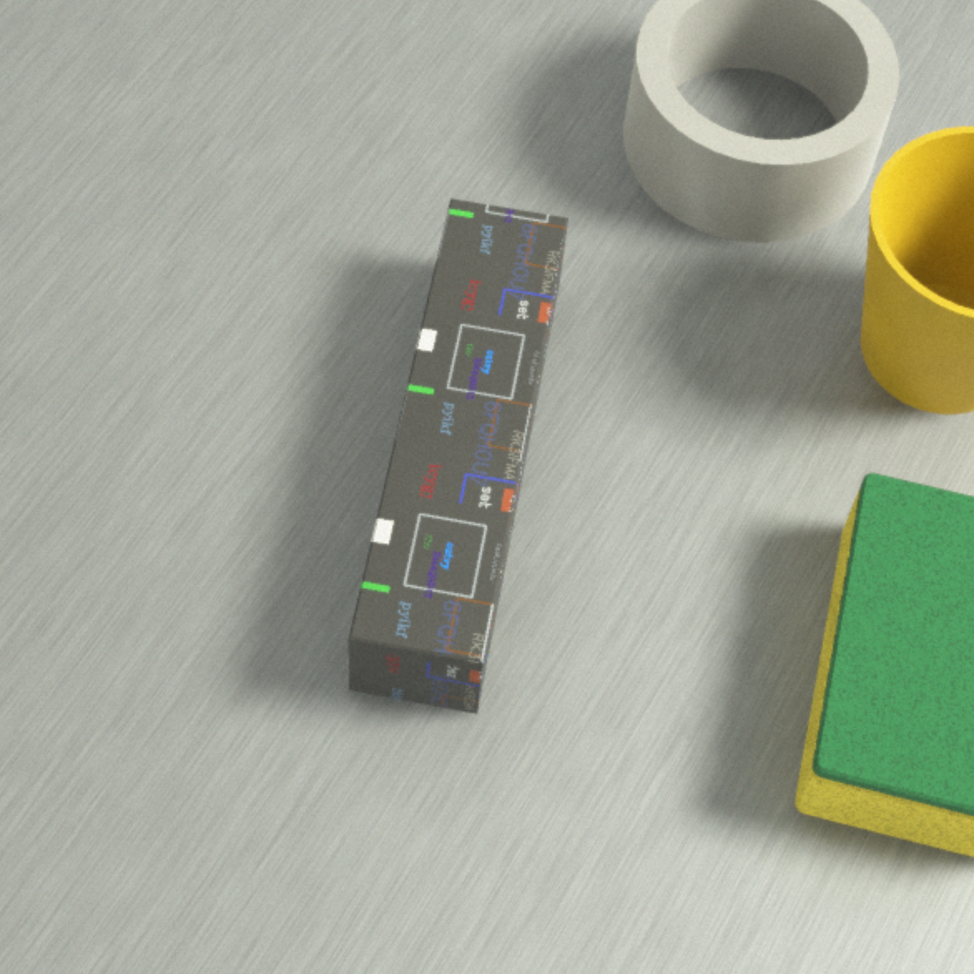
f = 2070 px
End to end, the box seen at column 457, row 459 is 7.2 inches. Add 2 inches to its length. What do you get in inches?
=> 9.2
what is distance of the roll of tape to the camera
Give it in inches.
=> 32.6
